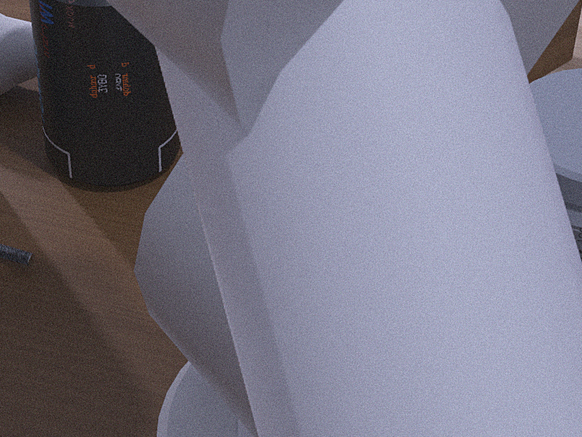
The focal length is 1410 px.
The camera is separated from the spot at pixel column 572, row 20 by 73.6 cm.
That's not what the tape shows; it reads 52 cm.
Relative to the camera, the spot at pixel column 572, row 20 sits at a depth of 52 cm.
